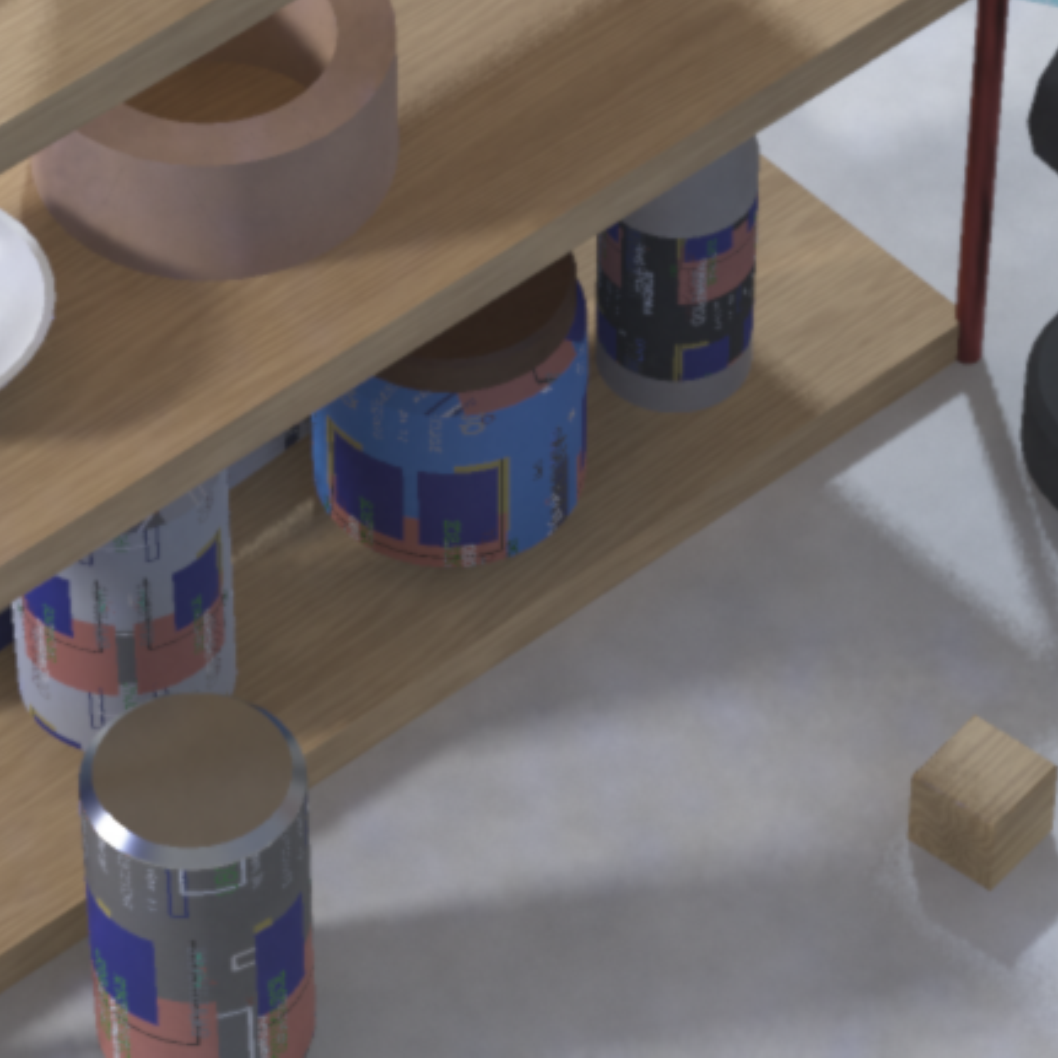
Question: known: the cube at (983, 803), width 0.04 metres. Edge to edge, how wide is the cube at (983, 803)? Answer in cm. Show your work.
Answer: Actual size = 4.0 cm (given)
No estimate is needed, so the answer is 4.0 cm.
